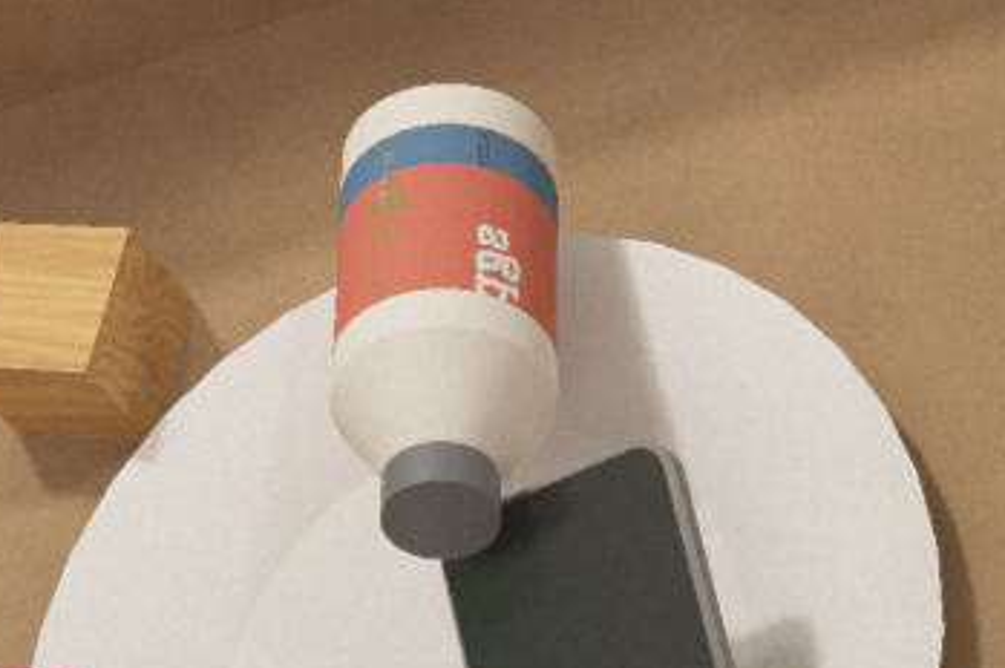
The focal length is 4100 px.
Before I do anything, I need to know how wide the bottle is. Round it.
Width-wise, the bottle comes in at 6 cm.
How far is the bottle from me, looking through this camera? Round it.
The camera sees the bottle at a depth of 103 cm.
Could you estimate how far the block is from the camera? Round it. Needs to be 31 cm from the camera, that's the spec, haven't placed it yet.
Along the camera's viewing axis, the block is 112 cm out.
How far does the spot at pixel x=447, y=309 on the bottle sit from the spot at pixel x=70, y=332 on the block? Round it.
A straight line from the spot at pixel x=70, y=332 on the block to the spot at pixel x=447, y=309 on the bottle would be 14 cm long.
